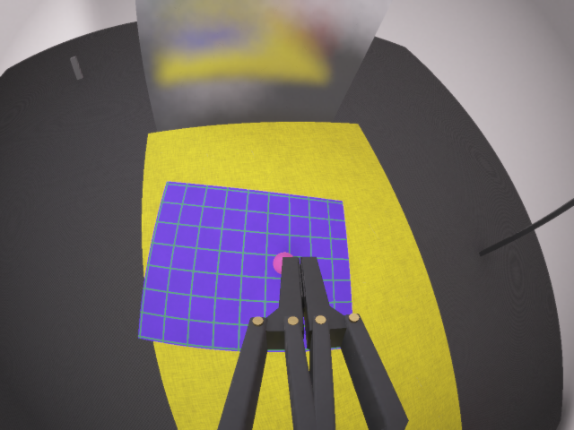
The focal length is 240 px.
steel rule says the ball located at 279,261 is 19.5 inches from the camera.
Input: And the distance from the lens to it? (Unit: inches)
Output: The distance between the lens and the ball located at 279,261 is 19.5 inches.
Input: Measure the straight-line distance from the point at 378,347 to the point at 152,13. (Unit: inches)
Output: Going straight from the point at 378,347 to the point at 152,13 covers 41.9 inches.
